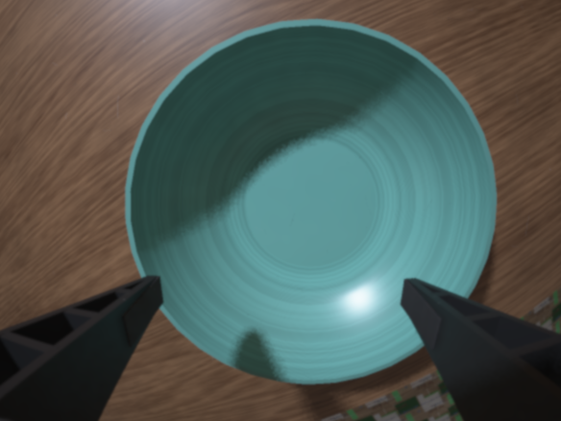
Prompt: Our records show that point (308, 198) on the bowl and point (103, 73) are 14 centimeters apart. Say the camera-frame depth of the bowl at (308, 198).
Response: The camera is 16 centimeters from the bowl at (308, 198).

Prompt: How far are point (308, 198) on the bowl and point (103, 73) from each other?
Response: Straight line: 14 centimeters.

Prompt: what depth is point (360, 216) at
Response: It's 16 centimeters away.

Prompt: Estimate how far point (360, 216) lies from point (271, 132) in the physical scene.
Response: Straight line: 6 centimeters.

